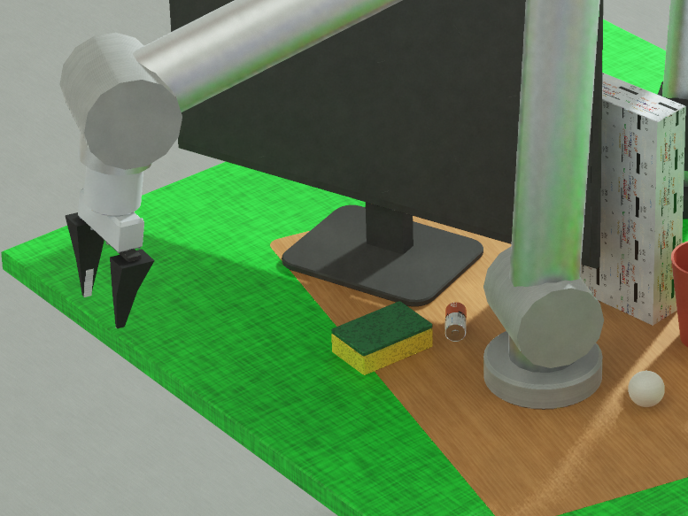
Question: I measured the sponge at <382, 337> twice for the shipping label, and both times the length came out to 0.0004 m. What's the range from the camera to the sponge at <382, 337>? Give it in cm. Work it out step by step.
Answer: 0.0004 m can't be right, so I'll go by the picture.
Real span ≈ 11.6 cm
Edges: (338, 355), (426, 319)
Span in the image = √((426 − 338)² + (355 − 319)²) = 95 px
Focal length ≈ 3110 px
Depth = focal length × real span / span in the image = 3110 × 11.6 / 95 = 379.7 cm
